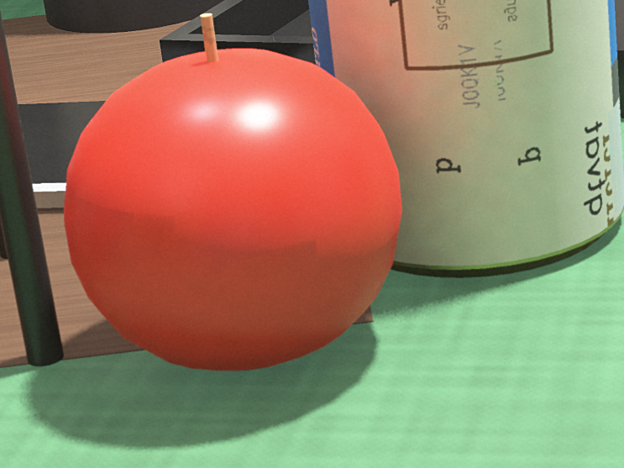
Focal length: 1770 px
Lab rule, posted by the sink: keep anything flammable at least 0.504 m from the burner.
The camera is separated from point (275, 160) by 0.354 m.
